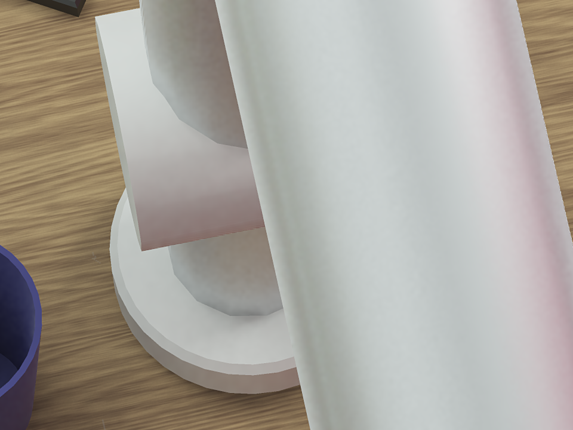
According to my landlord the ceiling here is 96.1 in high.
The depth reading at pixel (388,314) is 27 in.
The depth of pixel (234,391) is 52 in.
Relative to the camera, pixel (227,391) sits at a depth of 52.1 in.
